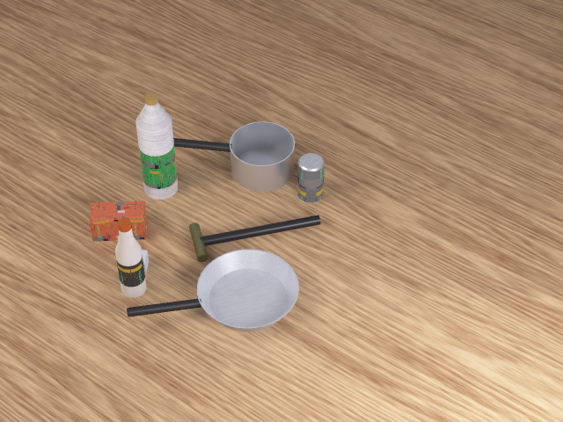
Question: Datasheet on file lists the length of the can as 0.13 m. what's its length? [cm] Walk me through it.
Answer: True span = 13.0 cm (as stated)
There's nothing to calculate: the length is 13.0 cm.
